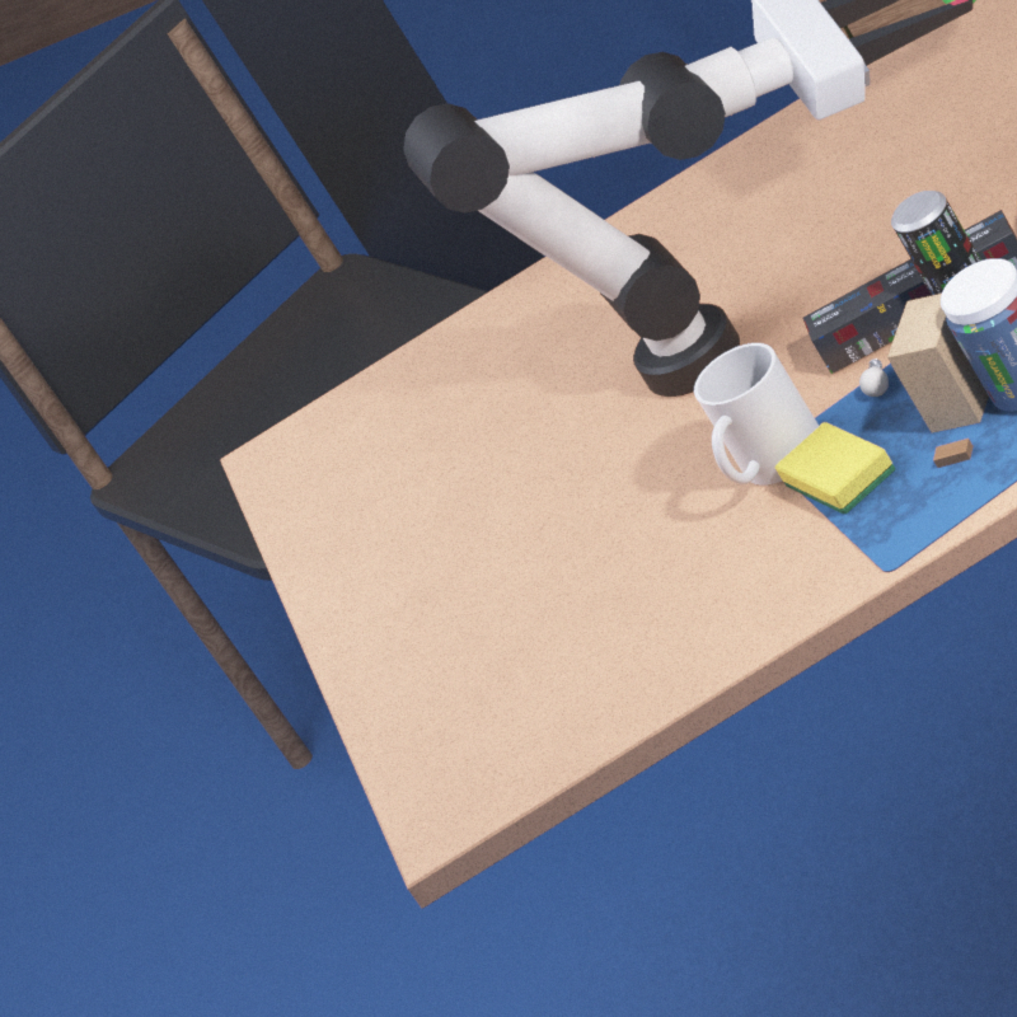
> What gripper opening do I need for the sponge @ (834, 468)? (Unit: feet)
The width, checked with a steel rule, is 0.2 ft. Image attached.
0.2 ft.
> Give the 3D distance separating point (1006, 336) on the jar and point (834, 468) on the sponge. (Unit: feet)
0.6 ft.
